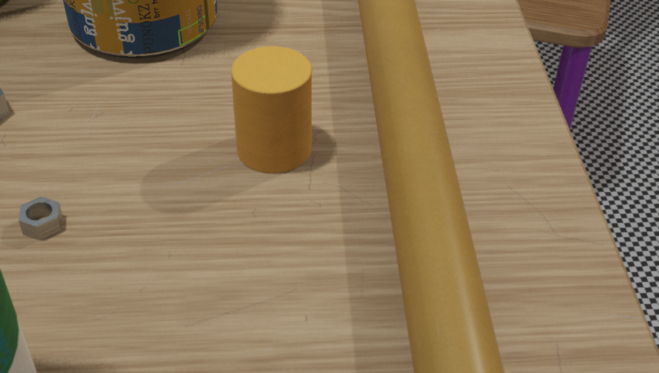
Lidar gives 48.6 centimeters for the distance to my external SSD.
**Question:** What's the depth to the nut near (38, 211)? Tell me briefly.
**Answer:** Somewhere near 30.5 centimeters.

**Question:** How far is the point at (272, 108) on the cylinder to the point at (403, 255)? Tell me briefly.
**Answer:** Just about 7.2 centimeters.

